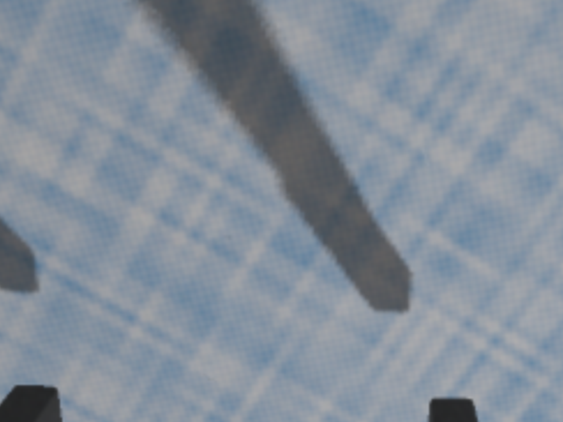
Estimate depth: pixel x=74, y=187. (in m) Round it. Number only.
0.16
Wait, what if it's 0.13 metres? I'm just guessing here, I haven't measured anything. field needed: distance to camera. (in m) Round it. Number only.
0.16
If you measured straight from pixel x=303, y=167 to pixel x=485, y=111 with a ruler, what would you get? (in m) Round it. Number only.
0.04
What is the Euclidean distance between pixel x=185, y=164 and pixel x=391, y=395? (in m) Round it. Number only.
0.07
